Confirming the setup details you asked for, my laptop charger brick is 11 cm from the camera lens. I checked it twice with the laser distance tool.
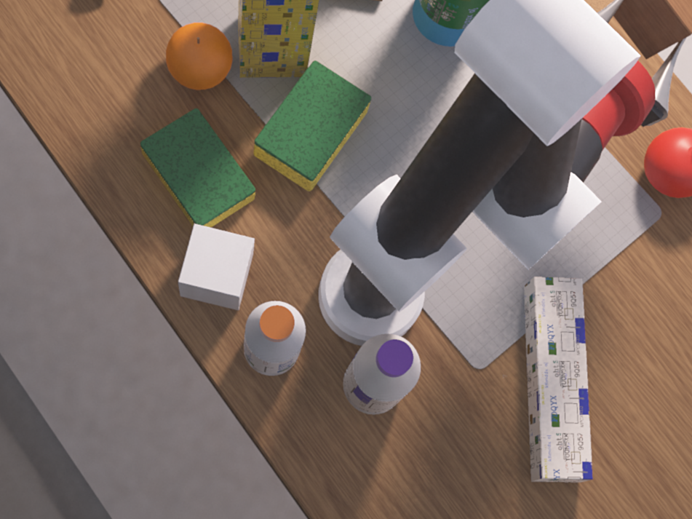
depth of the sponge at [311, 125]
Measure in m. 1.11 m.
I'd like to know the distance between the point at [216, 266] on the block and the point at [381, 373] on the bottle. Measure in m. 0.194 m.
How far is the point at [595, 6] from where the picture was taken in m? 1.11 m.
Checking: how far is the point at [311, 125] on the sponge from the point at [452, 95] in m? 0.162 m.
